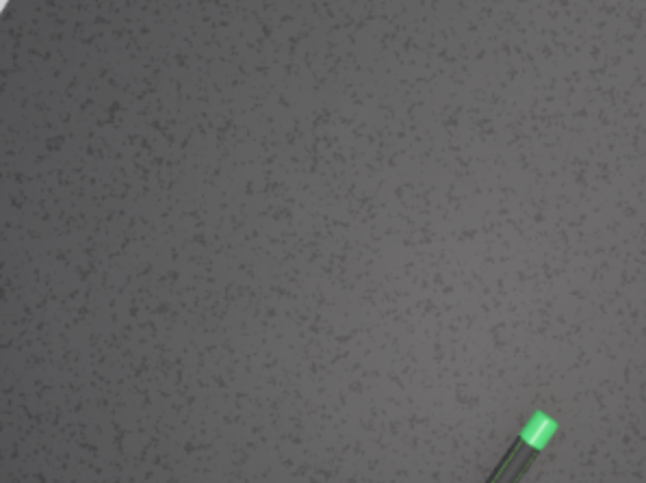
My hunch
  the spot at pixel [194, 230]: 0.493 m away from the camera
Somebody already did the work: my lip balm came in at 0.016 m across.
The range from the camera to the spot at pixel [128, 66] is 0.394 m.
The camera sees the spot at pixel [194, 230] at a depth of 0.387 m.
